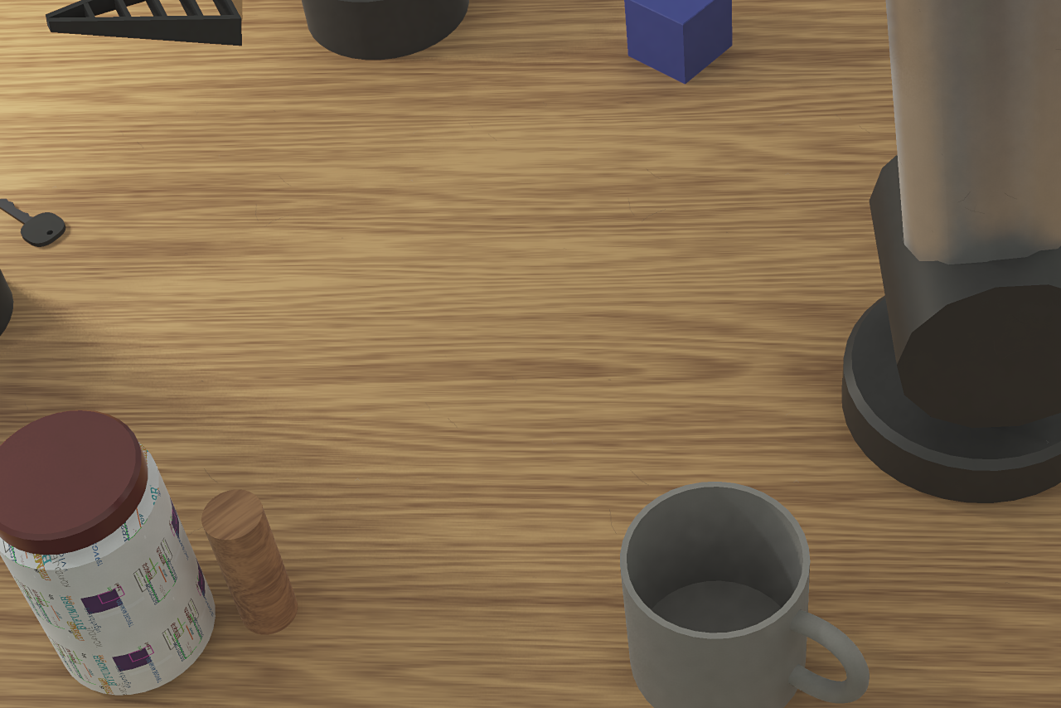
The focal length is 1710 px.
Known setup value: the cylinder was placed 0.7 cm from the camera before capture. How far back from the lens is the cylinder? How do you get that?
0.7 cm can't be right, so I'll go by the picture.
Real size ~ 2.8 cm
Endpoints: (223, 573), (278, 550)
Size in the image = sqrt((278 - 223)**2 + (573 - 550)**2) = 60 px
Depth = focal length * real size / size in the image = 1710 * 2.8 / 60 = 79.8 cm
